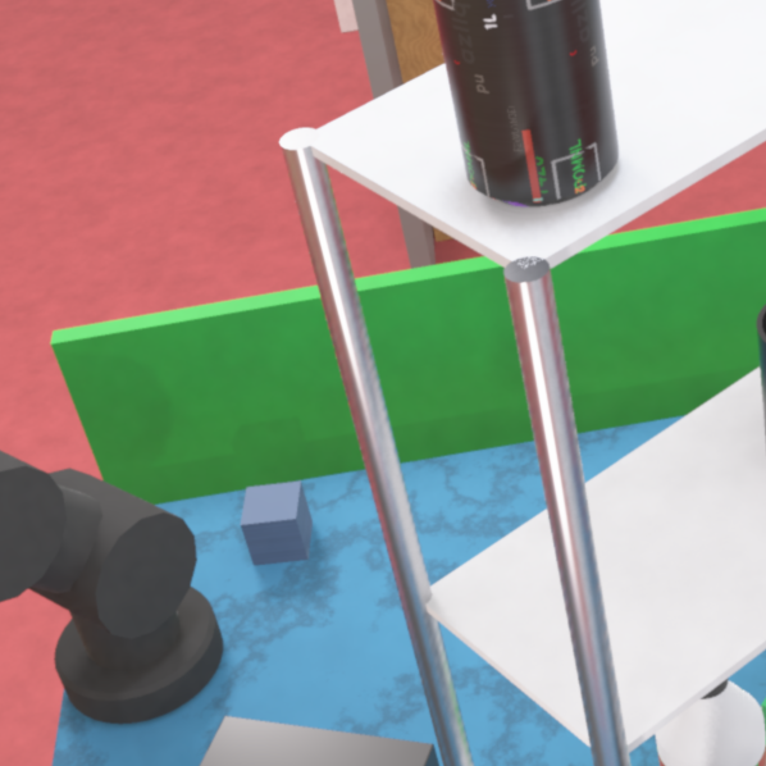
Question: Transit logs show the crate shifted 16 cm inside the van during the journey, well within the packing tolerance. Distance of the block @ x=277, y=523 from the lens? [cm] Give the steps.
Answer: Real size ≈ 6.1 cm
Edge pixels: (241, 527), (311, 519)
Apparent size = sqrt((311 - 241)^2 + (527 - 519)^2) = 70 px
Focal length ≈ 1770 px
Depth = focal length * real size / apparent size = 1770 * 6.1 / 70 = 154.2 cm
